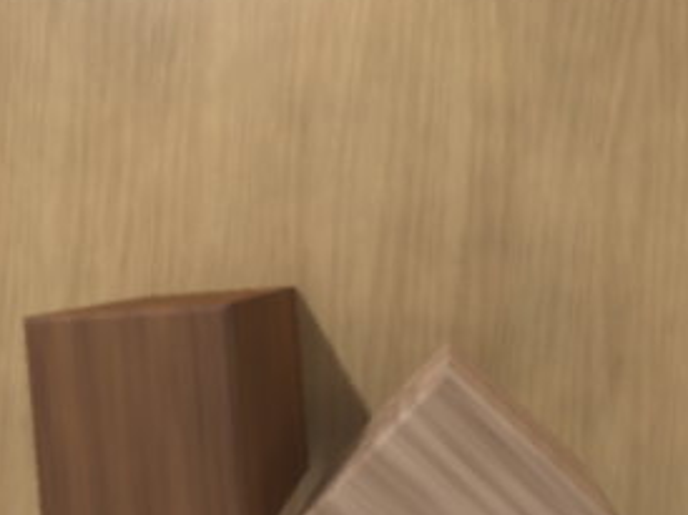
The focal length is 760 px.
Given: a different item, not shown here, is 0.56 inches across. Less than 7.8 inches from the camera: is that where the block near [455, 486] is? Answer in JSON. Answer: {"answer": true}
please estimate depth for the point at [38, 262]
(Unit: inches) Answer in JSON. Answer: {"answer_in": 8.5}
